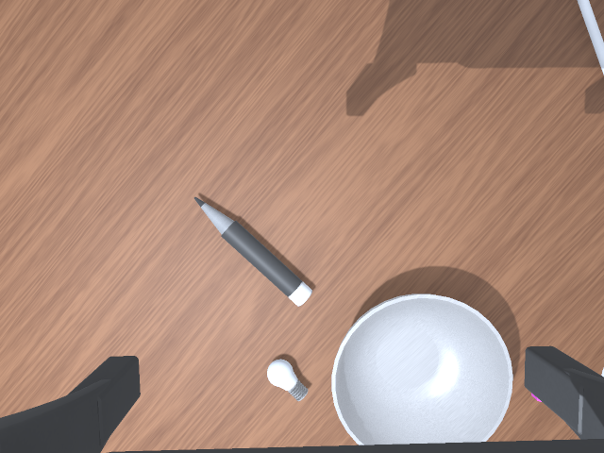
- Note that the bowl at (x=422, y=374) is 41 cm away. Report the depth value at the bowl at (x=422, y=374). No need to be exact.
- 41 cm
